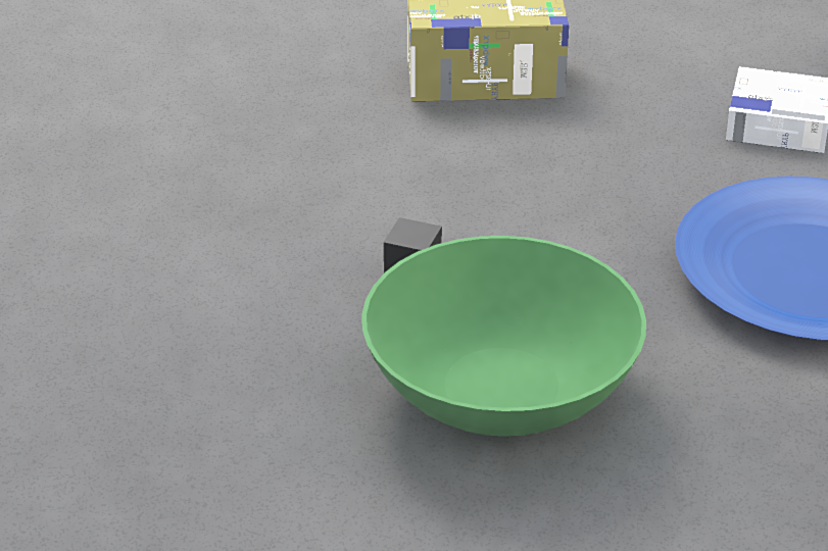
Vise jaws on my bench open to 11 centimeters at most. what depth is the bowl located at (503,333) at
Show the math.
True span ≈ 18.0 cm
Edges: (364, 336), (644, 336)
Span in pixels = 644 - 364 = 280 px
Focal length ≈ 1750 px
Distance = focal length × true span / span in pixels = 1750 × 18.0 / 280 = 112.5 cm
